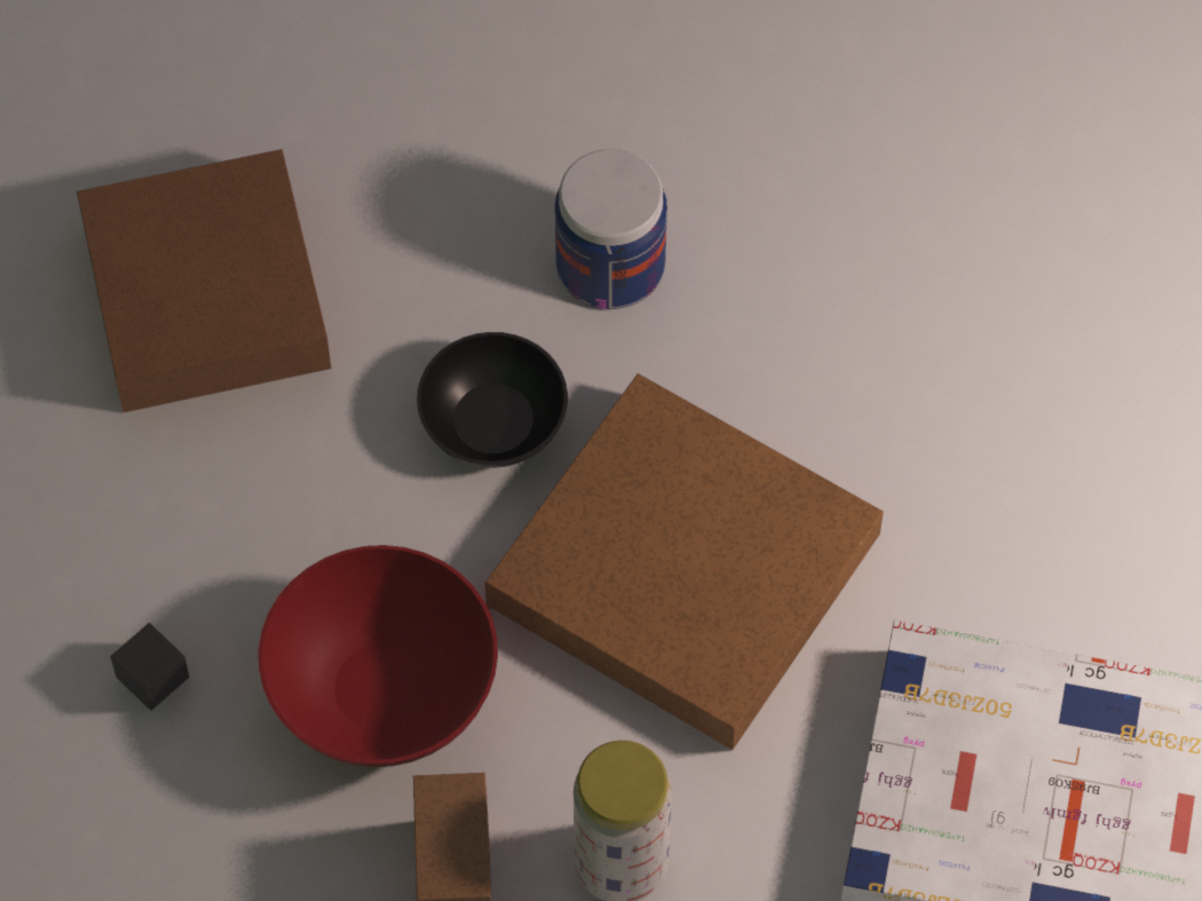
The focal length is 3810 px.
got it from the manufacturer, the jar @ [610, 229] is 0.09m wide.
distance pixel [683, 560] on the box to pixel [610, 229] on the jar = 0.28m
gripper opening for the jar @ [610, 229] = 0.09m
